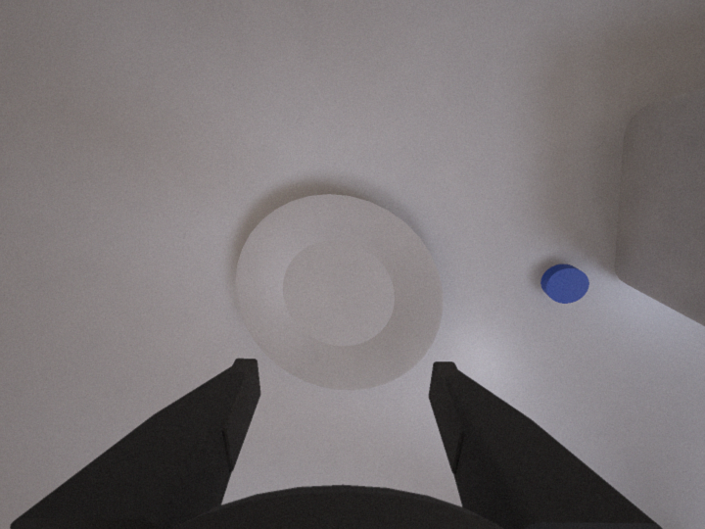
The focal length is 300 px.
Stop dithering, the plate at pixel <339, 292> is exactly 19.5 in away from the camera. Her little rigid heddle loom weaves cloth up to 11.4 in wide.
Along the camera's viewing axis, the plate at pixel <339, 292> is 19.5 in out.
